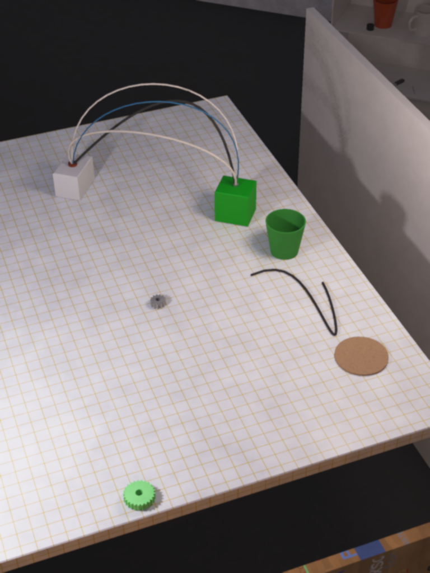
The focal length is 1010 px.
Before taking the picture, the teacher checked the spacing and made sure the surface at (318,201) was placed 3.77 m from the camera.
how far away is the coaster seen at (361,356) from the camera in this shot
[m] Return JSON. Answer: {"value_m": 2.55}
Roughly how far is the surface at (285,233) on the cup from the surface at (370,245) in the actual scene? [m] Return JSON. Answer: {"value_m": 0.74}
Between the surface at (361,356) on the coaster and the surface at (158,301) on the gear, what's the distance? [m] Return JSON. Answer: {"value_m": 0.56}
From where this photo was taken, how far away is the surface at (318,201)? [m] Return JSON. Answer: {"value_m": 3.77}
